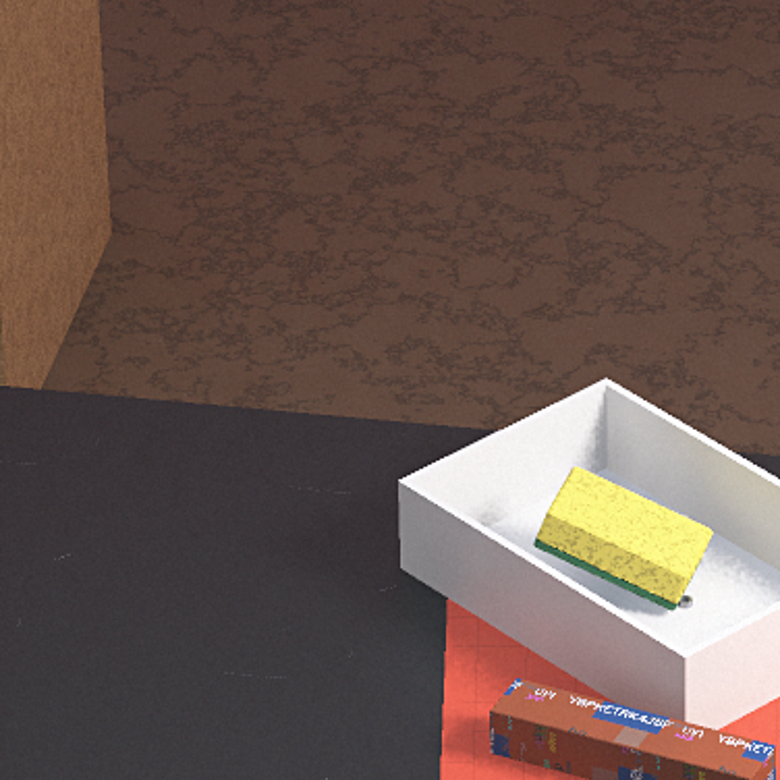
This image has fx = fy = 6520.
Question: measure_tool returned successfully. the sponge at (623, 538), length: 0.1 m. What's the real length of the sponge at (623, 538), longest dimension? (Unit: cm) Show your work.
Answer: Physical span ≈ 10.0 cm, as given
So the length is 10.0 cm.
